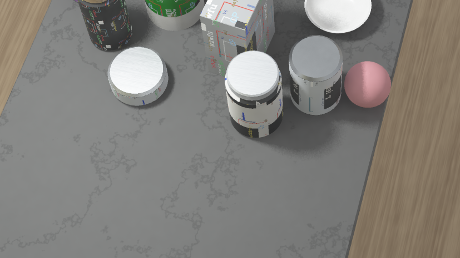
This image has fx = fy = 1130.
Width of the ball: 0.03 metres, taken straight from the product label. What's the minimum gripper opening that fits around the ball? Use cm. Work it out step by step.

Actual size: about 3.0 cm, as given
Answer: 3.0 cm
